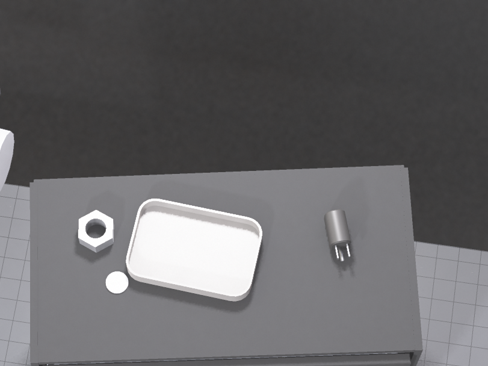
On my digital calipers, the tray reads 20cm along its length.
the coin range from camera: 260cm
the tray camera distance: 261cm
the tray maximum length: 20cm
